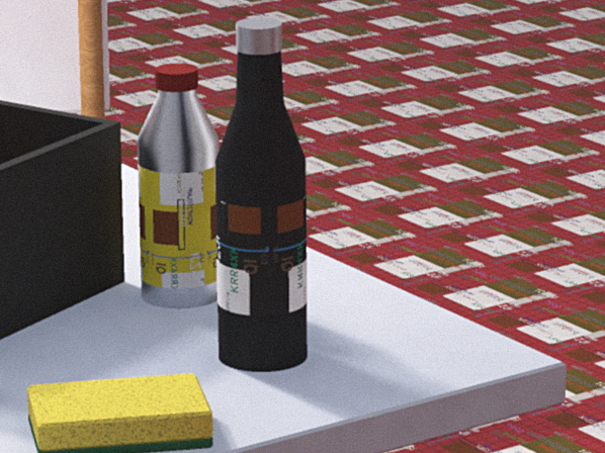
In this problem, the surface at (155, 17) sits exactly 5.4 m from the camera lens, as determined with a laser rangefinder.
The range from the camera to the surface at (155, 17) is 5.4 m.
